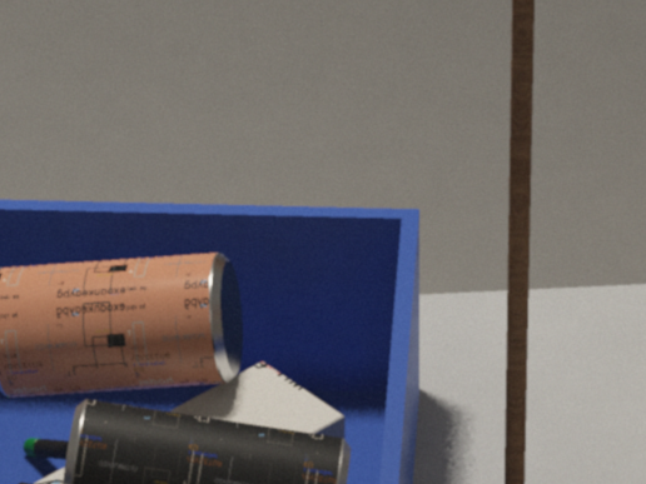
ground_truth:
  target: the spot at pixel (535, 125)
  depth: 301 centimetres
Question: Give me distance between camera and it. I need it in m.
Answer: 3.01

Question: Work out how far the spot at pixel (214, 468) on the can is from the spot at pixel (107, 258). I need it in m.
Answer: 0.22

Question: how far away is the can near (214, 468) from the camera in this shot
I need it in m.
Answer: 1.43

